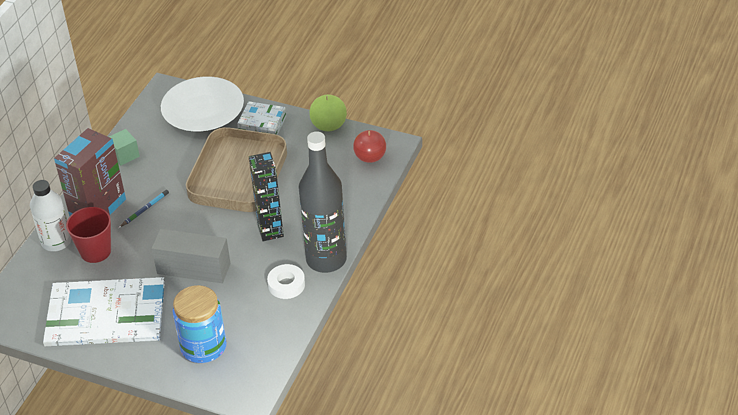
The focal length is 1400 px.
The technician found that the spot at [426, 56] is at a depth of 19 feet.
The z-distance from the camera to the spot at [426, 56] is 19 feet.
